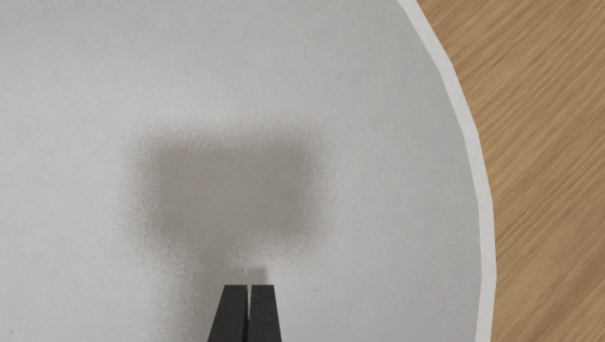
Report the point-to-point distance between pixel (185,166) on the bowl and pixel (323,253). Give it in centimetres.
~3.9 centimetres.

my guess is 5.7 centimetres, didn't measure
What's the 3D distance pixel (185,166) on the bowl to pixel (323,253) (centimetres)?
~3.9 centimetres.

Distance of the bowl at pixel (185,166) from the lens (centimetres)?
~11.5 centimetres.

